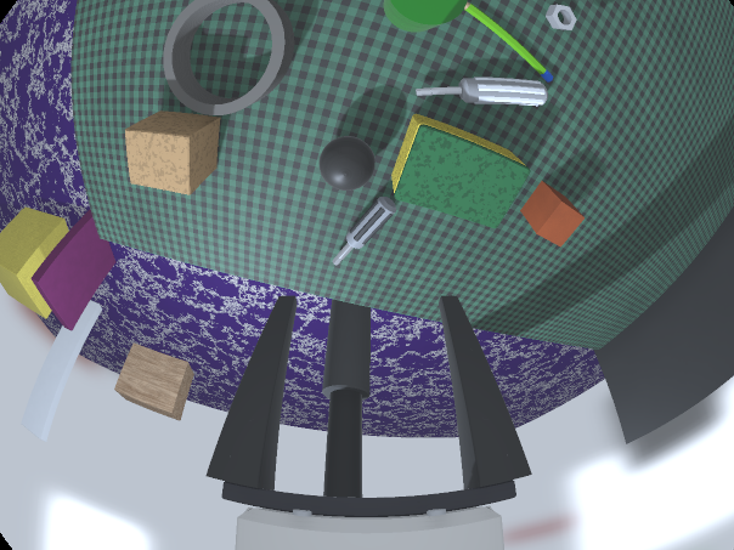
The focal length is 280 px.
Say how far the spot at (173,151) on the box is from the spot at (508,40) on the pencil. 239 mm
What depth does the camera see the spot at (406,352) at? 2096 mm
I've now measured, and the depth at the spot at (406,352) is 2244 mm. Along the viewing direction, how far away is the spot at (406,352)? 2244 mm
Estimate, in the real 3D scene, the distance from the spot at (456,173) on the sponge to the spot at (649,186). 278 mm
